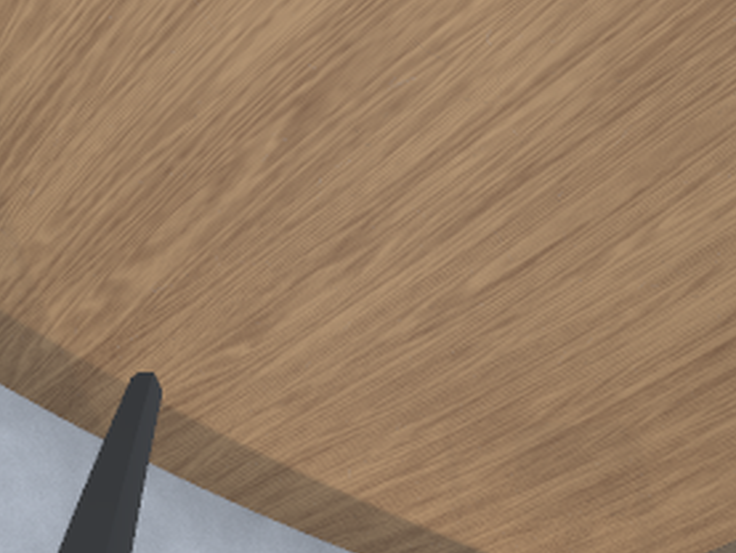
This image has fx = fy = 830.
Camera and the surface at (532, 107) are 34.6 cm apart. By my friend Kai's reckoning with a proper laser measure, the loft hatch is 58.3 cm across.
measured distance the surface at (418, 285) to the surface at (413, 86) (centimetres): 12.3
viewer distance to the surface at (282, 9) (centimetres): 31.6
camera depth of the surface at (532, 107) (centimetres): 34.6
